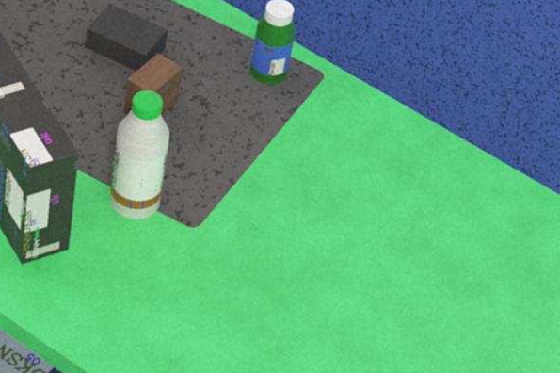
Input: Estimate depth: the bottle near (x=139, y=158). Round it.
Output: 2.3 meters.
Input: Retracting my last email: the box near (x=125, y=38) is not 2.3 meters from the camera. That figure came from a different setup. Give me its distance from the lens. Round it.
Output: 2.5 meters.
